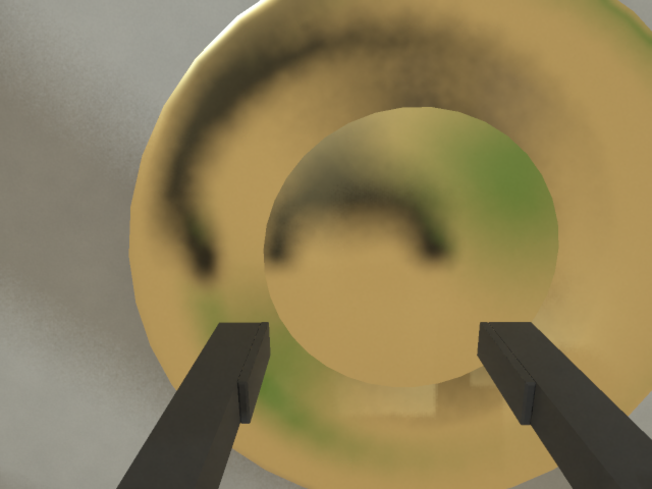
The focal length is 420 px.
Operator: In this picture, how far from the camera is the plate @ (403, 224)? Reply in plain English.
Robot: The plate @ (403, 224) sits about 15.1 centimetres away.
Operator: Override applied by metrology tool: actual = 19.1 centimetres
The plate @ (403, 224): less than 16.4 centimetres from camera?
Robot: No
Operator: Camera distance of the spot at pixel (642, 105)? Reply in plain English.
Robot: It's 15.9 centimetres away.
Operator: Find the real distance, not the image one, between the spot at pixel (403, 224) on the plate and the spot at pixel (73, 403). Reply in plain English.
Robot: It comes to 19.6 centimetres.
